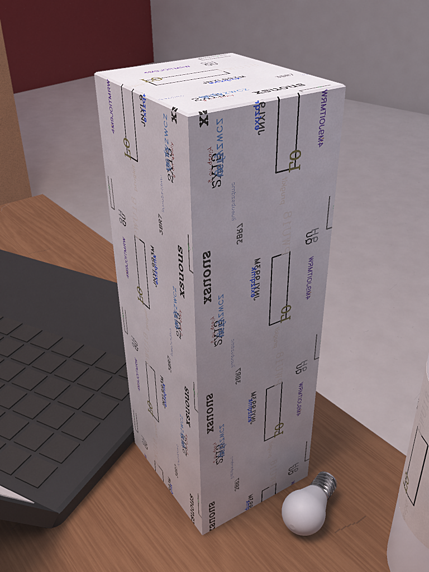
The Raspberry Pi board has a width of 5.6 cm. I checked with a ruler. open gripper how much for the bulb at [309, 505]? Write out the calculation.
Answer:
Depth ≈ 30.5 cm
Edges: (289, 494), (325, 508)
Span in pixels = √((325 − 289)² + (508 − 494)²) = 39 px
Focal length ≈ 610 px
True span = depth × span in pixels / focal length = 30.5 × 39 / 610 = 1.9 cm
